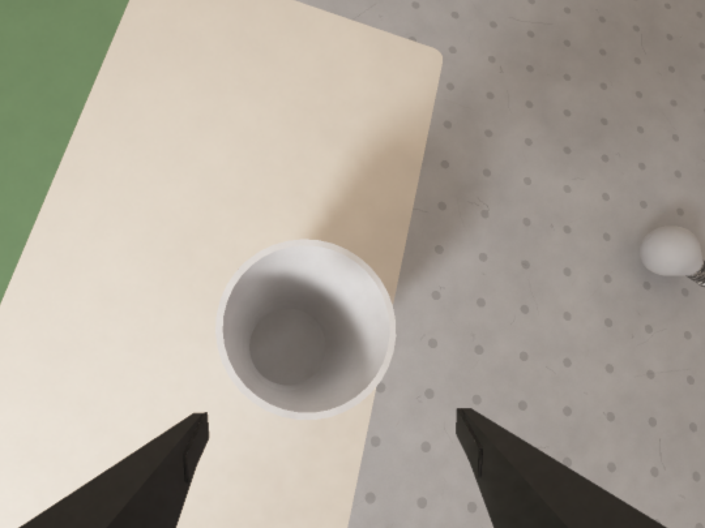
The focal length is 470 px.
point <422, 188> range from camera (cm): 36.6
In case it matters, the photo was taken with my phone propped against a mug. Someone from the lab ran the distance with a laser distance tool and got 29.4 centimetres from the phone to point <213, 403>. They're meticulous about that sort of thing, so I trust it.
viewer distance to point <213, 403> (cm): 29.4
